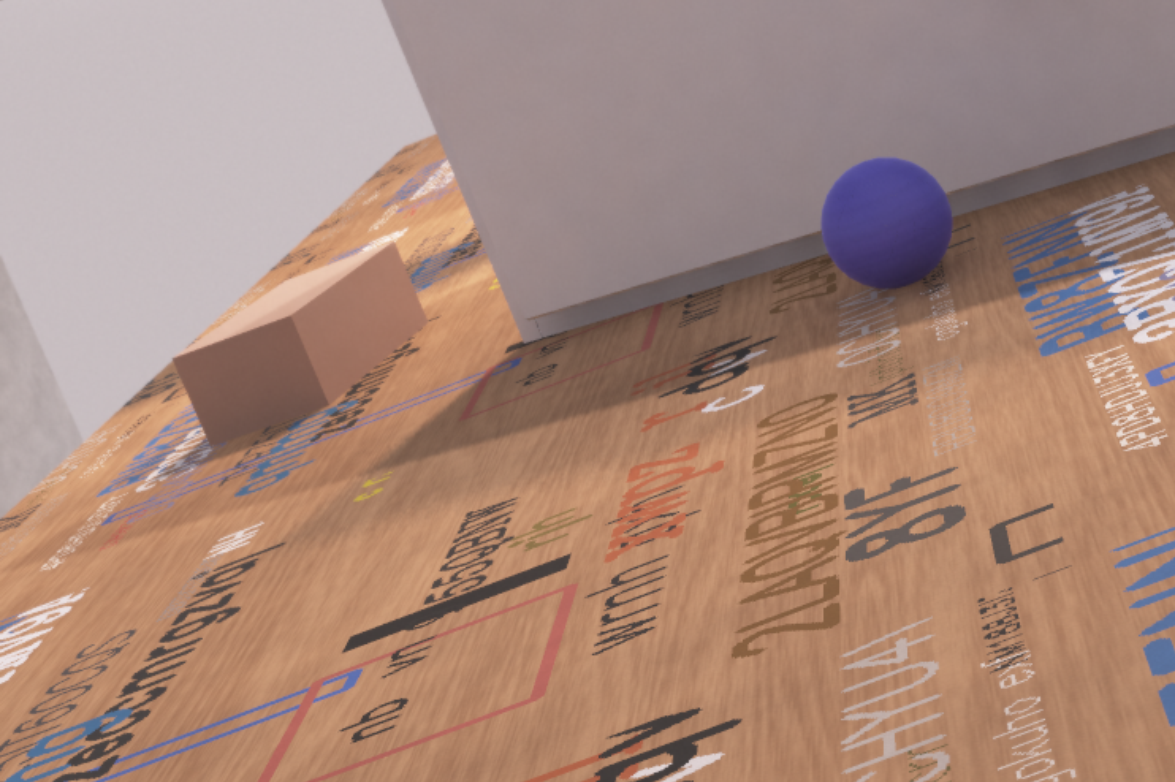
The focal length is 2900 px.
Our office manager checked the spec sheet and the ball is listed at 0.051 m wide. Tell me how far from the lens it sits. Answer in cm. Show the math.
Actual size: about 5.1 cm (your figure)
Opposite edges: (840, 269), (932, 177)
Size in the image = sqrt((932 - 840)^2 + (269 - 177)^2) = 130 px
Depth = focal length * actual size / size in the image = 2900 * 5.1 / 130 = 113.8 cm
